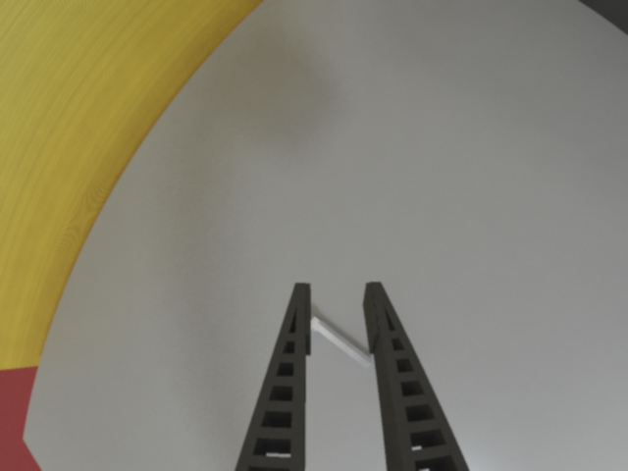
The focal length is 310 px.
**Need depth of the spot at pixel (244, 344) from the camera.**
26.1 cm.

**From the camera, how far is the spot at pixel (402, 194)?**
25.3 cm.

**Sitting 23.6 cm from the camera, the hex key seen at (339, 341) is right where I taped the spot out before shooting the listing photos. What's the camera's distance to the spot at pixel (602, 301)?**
19.3 cm.

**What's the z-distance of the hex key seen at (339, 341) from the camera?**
23.6 cm.

